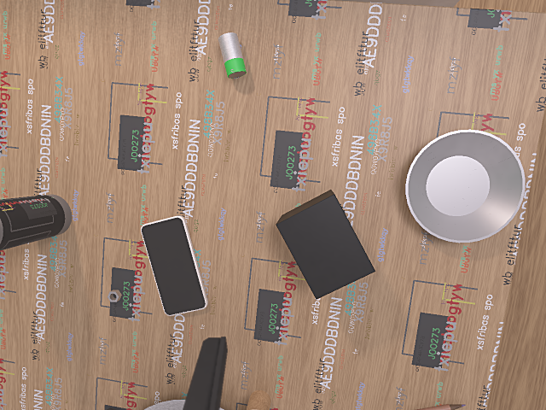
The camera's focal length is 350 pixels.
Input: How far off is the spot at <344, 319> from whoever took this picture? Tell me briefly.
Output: The depth of the spot at <344, 319> is 0.497 m.
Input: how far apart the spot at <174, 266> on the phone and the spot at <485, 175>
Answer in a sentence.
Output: The Euclidean distance from the spot at <174, 266> on the phone to the spot at <485, 175> measures 0.441 m.
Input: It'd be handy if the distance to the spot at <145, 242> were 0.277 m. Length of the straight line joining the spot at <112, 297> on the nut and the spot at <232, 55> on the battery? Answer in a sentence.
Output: The straight-line distance between the spot at <112, 297> on the nut and the spot at <232, 55> on the battery is 0.393 m.
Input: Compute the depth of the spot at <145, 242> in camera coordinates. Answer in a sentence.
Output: The distance between the lens and the spot at <145, 242> is 0.511 m.
